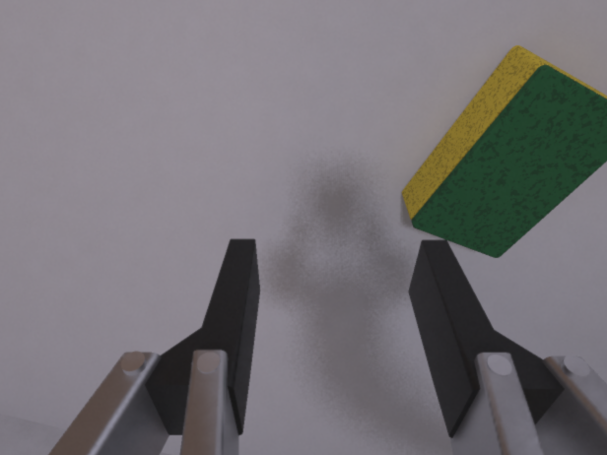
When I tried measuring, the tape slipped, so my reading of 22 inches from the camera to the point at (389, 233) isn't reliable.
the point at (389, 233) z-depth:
11.9 inches
